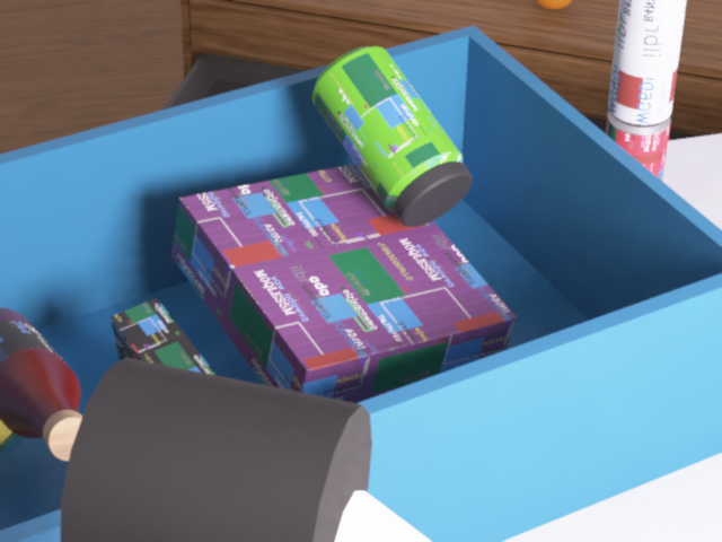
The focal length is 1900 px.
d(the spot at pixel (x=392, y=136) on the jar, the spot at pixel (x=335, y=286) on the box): 12.9 cm
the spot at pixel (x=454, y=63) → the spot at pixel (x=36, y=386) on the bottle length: 52.2 cm
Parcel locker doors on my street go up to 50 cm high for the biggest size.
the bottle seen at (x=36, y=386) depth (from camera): 129.9 cm
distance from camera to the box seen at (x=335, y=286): 142.4 cm
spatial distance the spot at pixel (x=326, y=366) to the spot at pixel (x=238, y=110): 28.7 cm
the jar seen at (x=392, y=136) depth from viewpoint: 146.2 cm
